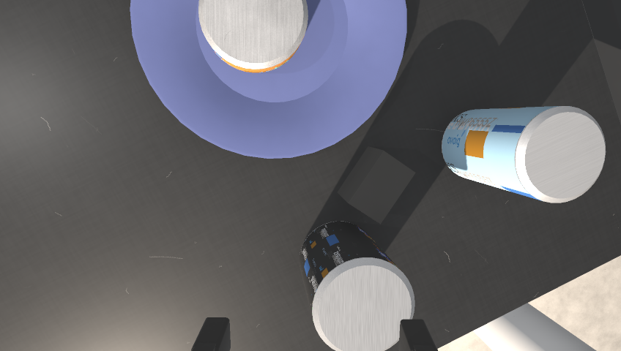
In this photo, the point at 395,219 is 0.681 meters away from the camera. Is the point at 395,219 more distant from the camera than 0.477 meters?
yes
